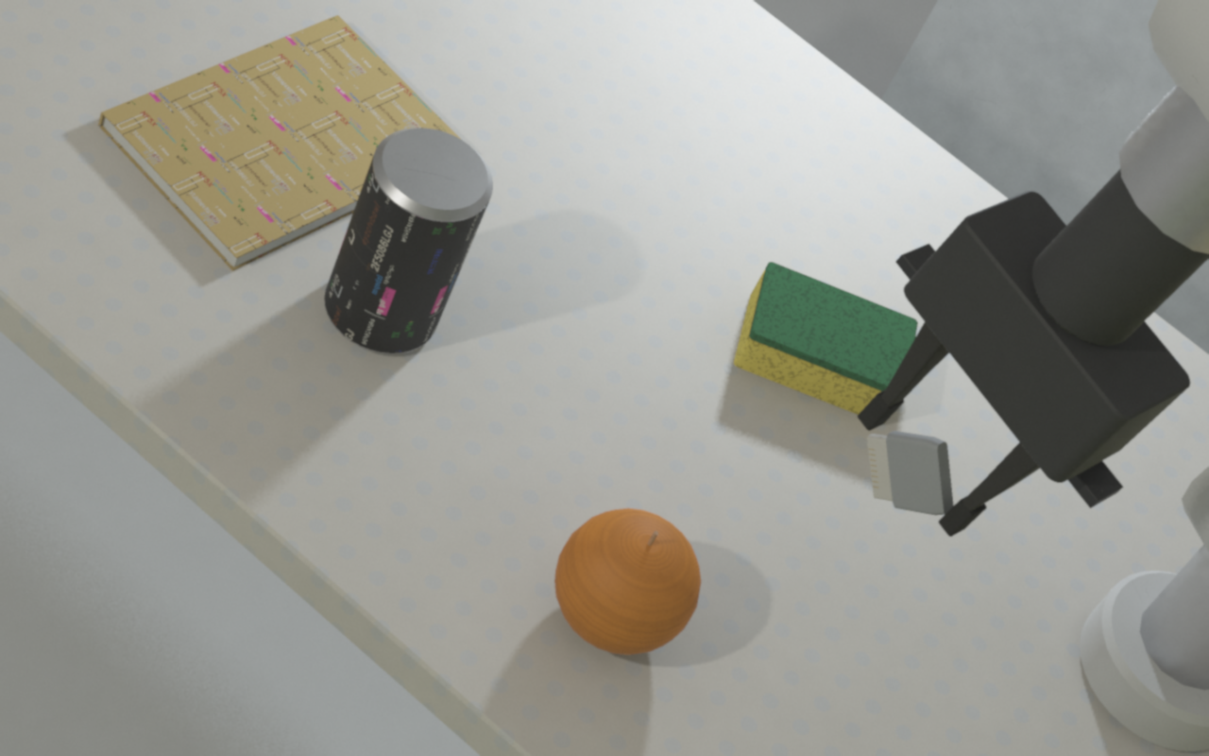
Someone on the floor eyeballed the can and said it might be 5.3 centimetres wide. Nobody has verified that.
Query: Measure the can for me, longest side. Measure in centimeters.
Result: 13.2 cm
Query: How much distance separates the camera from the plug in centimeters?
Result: 104.5 cm
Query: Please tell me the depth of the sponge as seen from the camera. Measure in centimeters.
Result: 141.7 cm
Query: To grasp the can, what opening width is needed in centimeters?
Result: 6.4 cm
